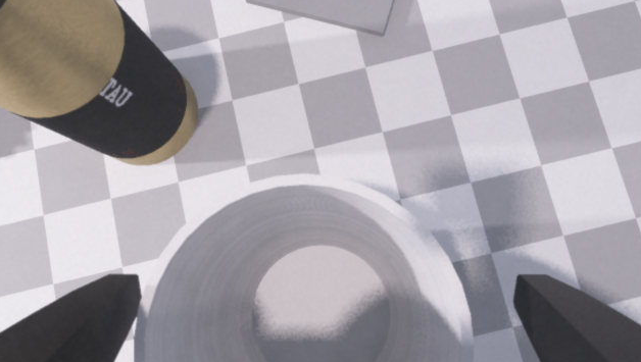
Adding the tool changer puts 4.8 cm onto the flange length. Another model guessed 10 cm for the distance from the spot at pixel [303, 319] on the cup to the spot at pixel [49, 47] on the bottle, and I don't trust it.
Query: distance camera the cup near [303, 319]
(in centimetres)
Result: ~19.8 cm
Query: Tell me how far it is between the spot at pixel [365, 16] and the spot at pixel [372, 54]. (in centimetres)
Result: ~1.7 cm
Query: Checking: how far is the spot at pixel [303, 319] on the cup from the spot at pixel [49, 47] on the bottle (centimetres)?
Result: ~13.1 cm
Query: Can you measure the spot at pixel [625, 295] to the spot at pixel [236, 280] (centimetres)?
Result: ~15.6 cm
